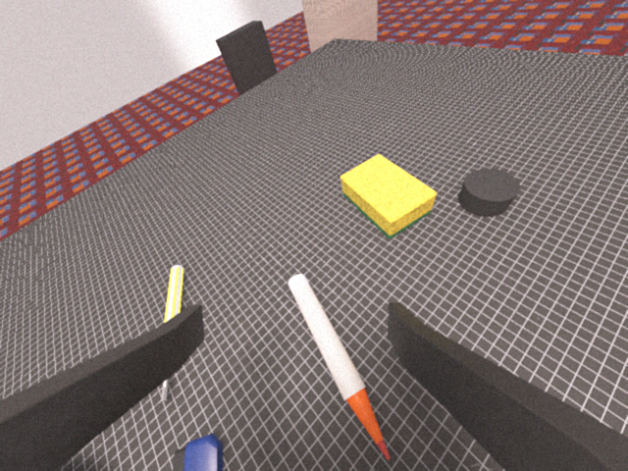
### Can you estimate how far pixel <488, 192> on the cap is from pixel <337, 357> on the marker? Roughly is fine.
~0.2 meters.

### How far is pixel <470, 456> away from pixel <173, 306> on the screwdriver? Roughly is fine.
~0.26 meters.

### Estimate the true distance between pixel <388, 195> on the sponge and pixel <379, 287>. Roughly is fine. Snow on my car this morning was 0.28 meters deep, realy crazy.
~0.09 meters.

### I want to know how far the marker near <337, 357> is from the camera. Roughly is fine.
~0.17 meters.

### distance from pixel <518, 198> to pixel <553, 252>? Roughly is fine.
~0.06 meters.

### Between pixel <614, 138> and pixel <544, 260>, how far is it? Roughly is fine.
~0.19 meters.

